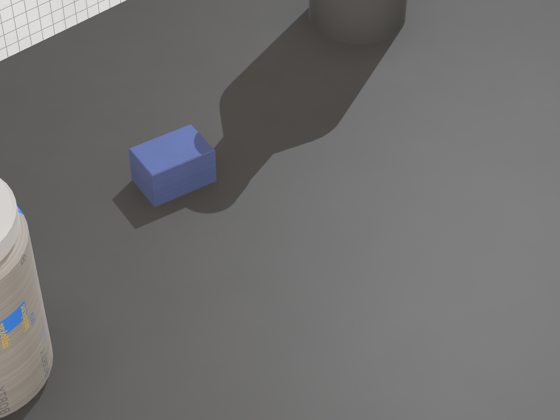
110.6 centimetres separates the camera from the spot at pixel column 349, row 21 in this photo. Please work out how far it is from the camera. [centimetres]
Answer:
110.6 centimetres.
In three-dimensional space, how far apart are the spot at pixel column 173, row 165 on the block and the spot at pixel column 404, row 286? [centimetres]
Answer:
Straight line: 21.2 centimetres.
